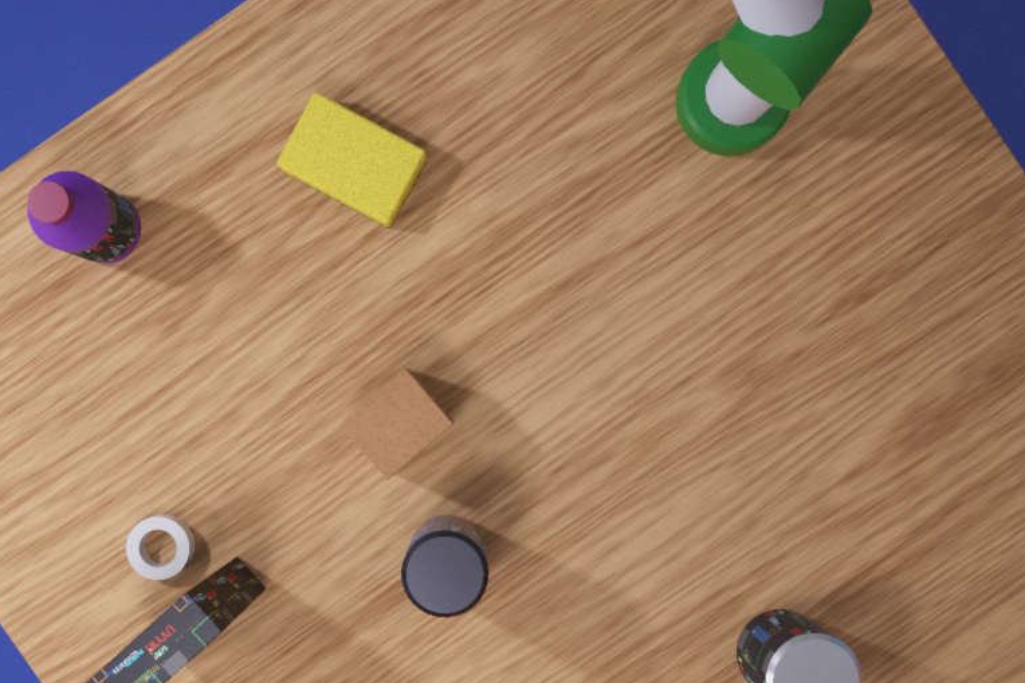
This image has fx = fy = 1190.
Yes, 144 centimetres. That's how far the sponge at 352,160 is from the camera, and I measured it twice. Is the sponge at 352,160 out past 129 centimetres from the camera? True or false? True
